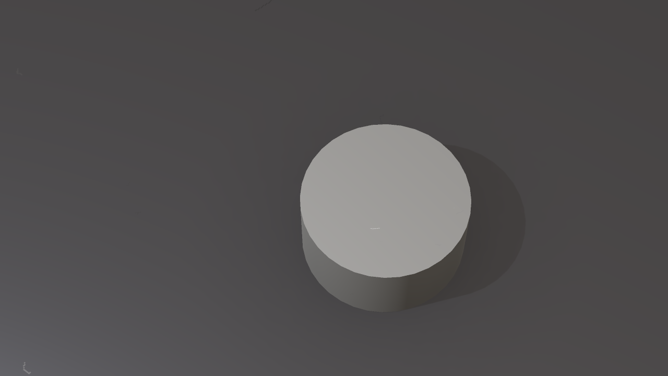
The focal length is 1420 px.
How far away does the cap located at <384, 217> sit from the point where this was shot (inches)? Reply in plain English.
Relative to the camera, the cap located at <384, 217> sits at a depth of 17 inches.
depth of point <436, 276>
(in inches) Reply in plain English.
Point <436, 276> sits 17.1 inches from the camera.
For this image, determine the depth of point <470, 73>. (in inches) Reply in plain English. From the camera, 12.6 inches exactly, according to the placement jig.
Point <470, 73> has a depth from the camera of 12.6 inches.
